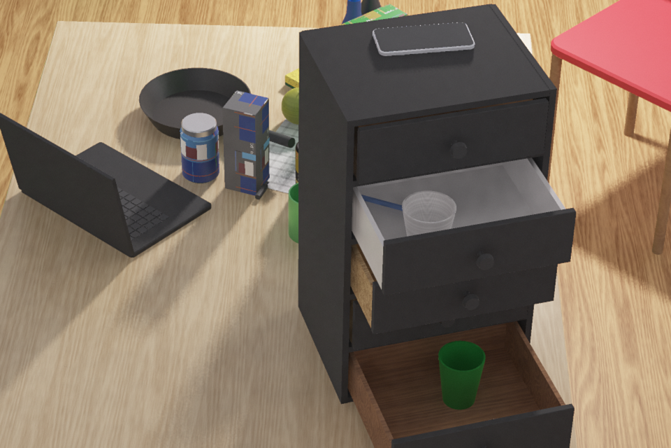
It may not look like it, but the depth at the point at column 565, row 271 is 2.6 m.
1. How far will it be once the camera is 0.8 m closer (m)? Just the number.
1.8
